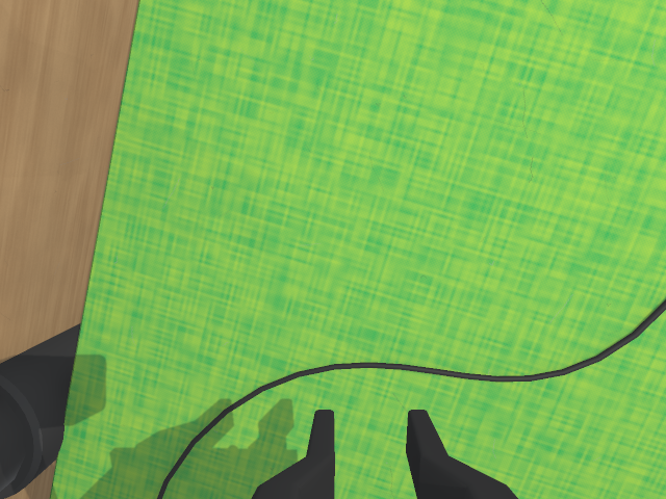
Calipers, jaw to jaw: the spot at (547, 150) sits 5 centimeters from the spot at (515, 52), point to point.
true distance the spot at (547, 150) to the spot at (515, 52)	5 centimeters
